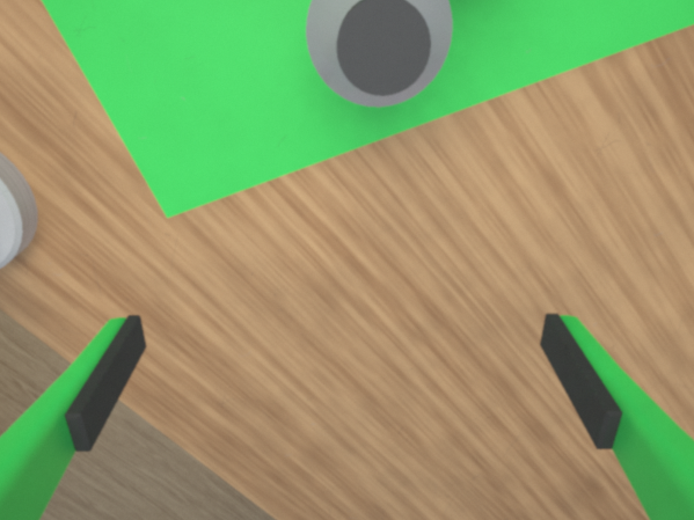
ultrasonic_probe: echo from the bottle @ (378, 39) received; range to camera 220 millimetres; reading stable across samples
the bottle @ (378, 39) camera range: 220 millimetres.
